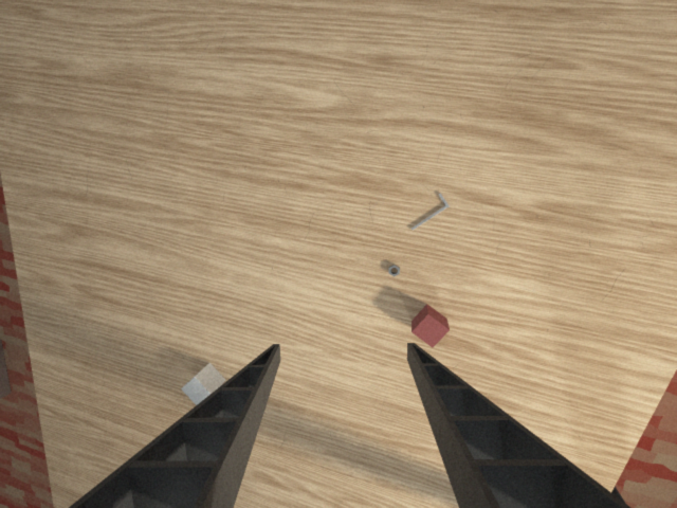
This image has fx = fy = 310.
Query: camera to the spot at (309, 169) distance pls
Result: 379 mm
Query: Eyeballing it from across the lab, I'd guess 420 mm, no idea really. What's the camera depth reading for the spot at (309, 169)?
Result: 379 mm
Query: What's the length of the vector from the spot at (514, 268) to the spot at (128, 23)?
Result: 553 mm
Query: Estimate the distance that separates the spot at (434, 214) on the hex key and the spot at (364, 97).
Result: 152 mm
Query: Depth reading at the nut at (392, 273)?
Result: 382 mm
